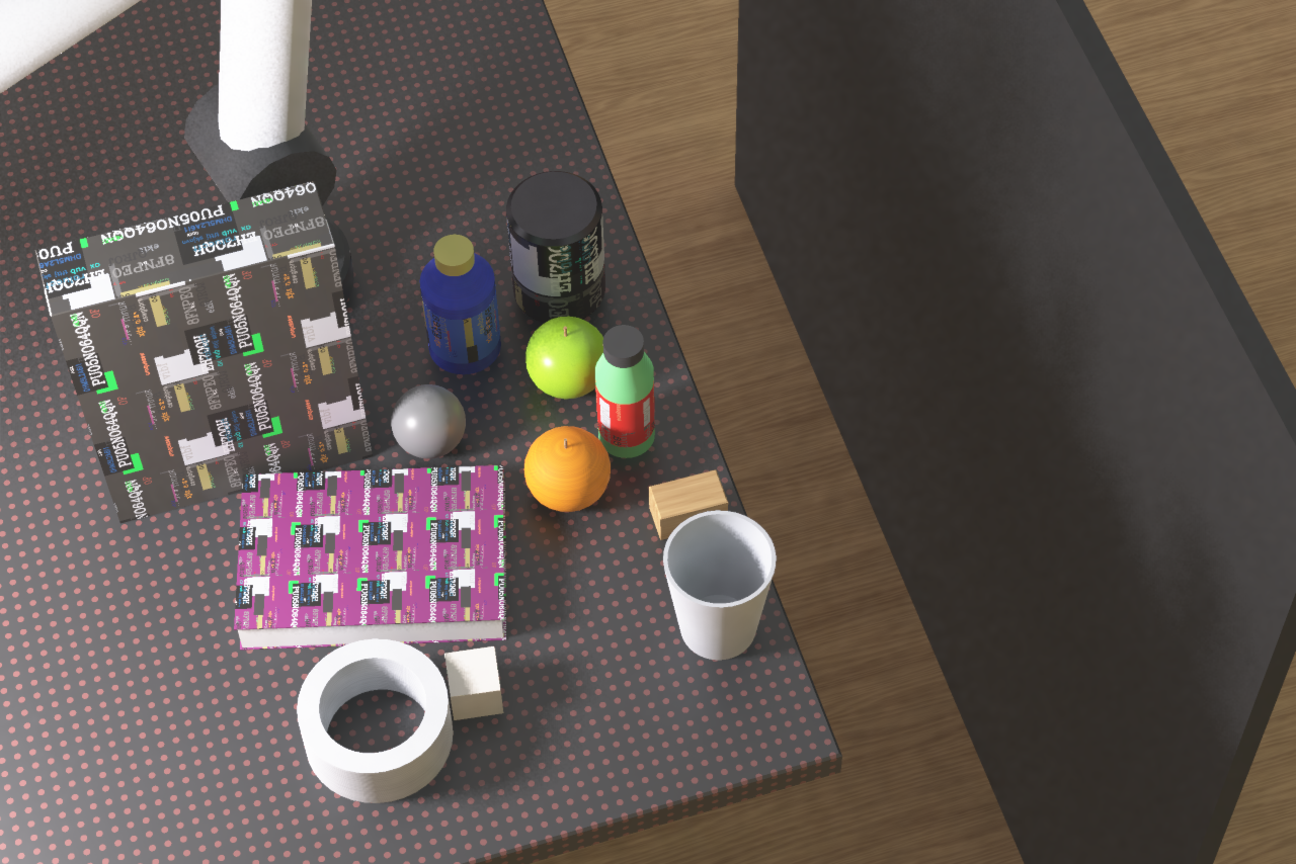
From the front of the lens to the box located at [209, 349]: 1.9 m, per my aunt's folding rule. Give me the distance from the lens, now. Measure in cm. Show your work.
Depth: about 190.0 cm (given)
Answer: 190.0 cm
